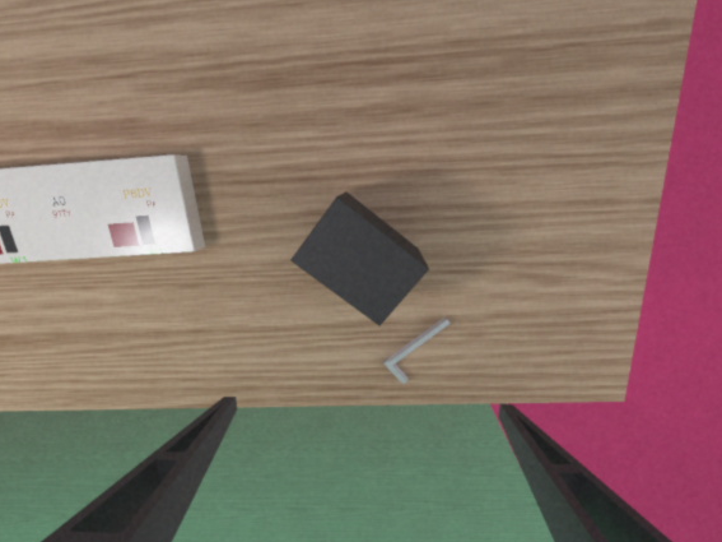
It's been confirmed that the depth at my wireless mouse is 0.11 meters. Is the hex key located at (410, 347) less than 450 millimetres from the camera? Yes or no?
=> Yes.
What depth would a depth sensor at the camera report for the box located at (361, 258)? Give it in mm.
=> 251 millimetres.
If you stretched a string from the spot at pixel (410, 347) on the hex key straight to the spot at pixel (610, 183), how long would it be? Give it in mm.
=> 231 millimetres.
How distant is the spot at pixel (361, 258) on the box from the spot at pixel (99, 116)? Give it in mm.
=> 270 millimetres.
